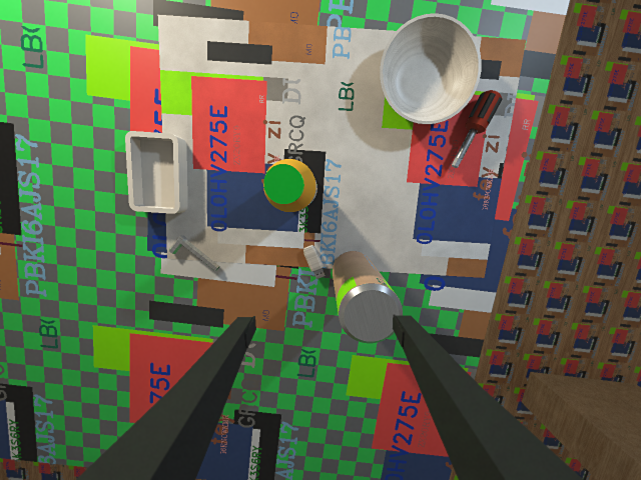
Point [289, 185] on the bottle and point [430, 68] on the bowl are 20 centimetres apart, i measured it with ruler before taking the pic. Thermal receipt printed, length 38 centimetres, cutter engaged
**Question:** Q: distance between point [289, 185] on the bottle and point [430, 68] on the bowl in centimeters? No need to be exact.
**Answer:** 20 centimetres

